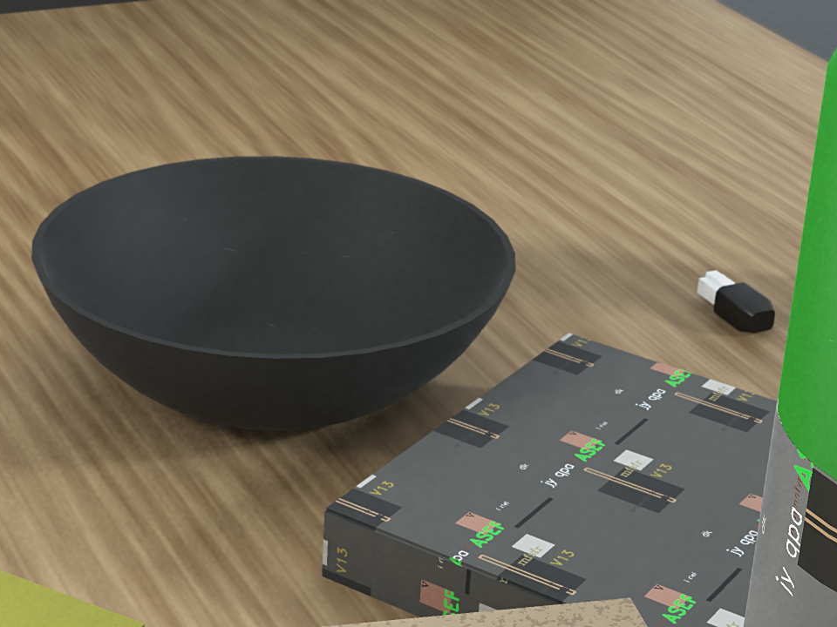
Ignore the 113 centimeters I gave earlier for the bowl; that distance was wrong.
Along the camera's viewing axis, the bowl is 83.3 centimeters out.
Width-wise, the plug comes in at 1.8 centimeters.
